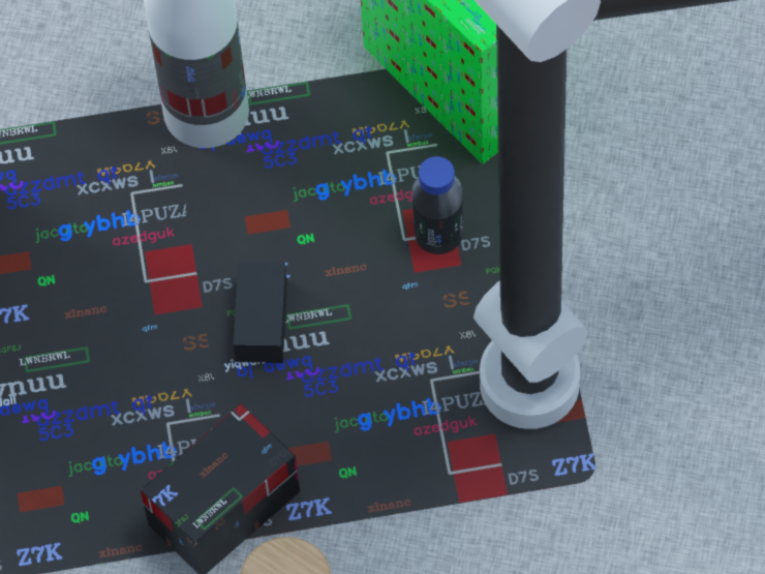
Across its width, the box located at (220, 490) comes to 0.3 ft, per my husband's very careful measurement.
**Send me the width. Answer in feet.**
0.3

